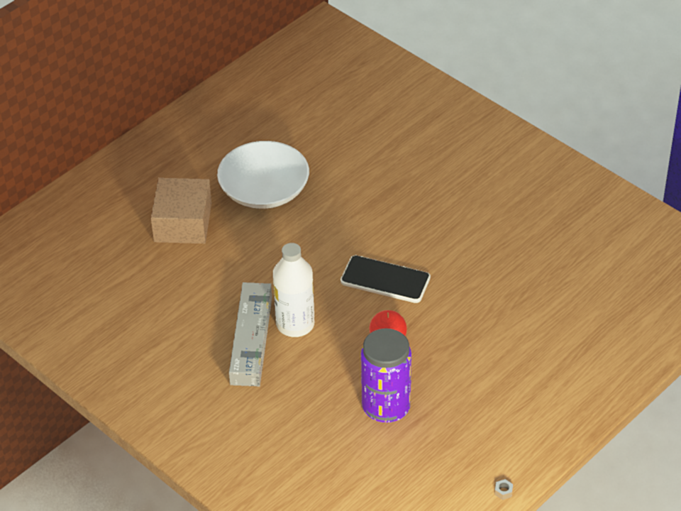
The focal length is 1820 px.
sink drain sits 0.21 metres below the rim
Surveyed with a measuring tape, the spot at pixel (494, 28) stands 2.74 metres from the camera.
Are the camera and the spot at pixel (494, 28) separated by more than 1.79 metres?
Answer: yes
